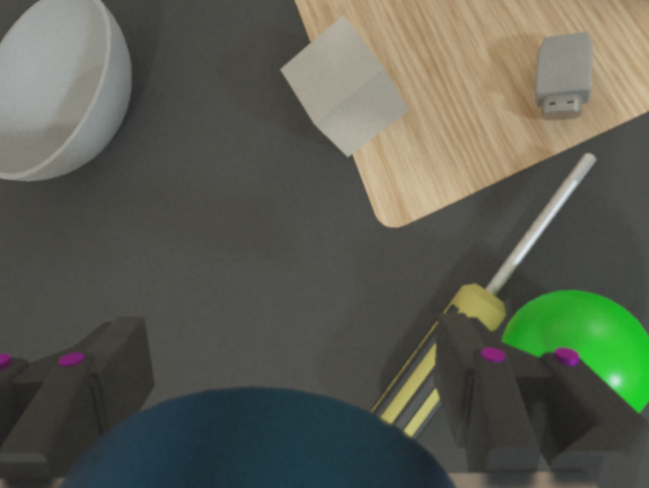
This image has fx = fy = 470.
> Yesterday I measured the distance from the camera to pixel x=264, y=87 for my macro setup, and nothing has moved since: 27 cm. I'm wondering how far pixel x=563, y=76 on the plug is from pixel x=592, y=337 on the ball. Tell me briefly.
From pixel x=592, y=337 on the ball to pixel x=563, y=76 on the plug it is 10.7 cm.
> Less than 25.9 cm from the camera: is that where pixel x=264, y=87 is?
no
